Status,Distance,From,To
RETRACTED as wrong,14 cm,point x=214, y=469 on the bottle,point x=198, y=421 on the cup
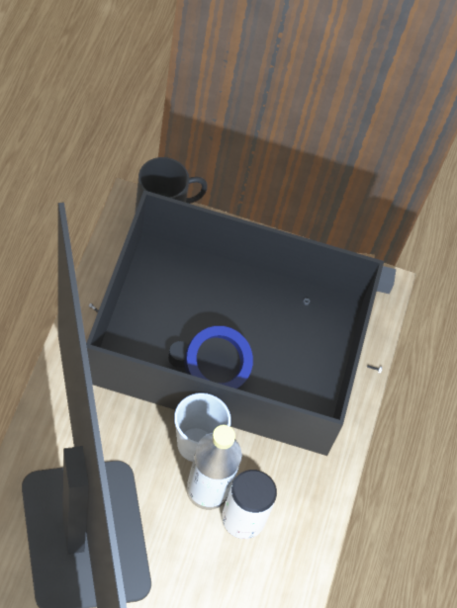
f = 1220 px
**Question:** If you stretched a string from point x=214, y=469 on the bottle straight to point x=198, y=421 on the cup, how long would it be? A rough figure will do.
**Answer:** Taking depth into account, point x=214, y=469 on the bottle and point x=198, y=421 on the cup are 18 cm apart.

